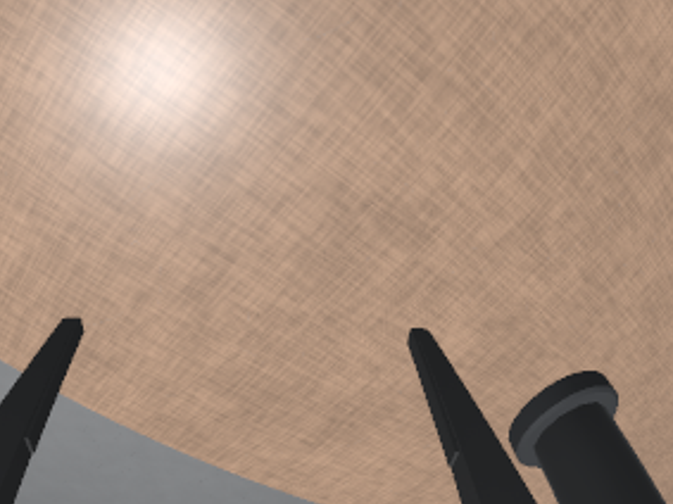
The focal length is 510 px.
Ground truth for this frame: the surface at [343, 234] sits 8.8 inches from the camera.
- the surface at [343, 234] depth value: 8.8 inches.
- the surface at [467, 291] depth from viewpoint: 10 inches.
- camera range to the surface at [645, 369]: 13 inches.
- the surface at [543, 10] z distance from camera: 7.4 inches.
